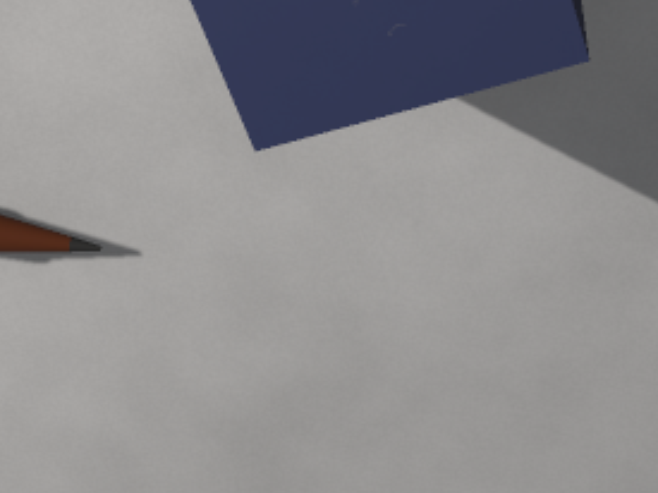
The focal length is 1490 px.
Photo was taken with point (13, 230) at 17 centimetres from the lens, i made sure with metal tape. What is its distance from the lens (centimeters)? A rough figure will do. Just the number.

17

